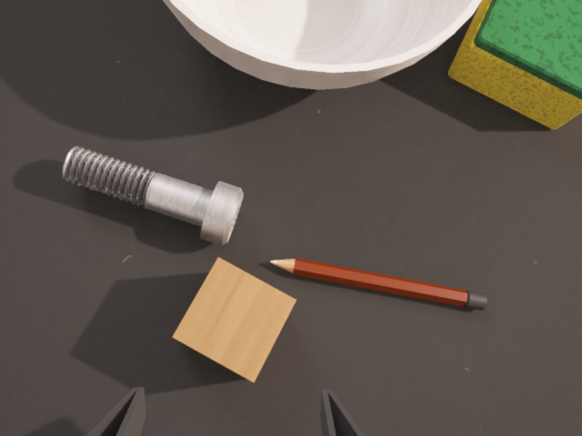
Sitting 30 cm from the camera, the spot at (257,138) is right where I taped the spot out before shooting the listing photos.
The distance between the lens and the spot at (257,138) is 30 cm.
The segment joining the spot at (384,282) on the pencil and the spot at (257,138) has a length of 10.8 cm.
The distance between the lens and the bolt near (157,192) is 25.8 cm.
